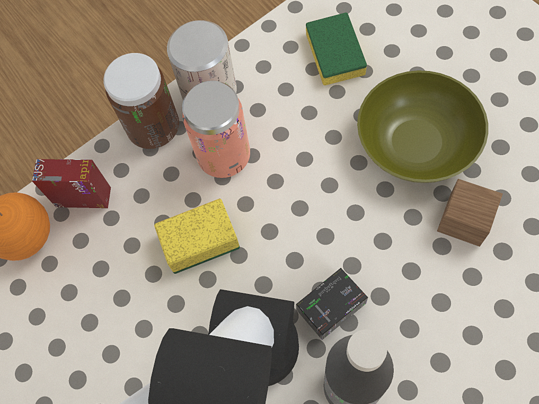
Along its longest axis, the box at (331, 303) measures 2.7 inches.
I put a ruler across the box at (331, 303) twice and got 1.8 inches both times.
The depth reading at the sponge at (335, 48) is 33.6 inches.
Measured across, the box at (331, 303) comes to 1.8 inches.
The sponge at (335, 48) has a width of 2.4 inches.
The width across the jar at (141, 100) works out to 2.6 inches.
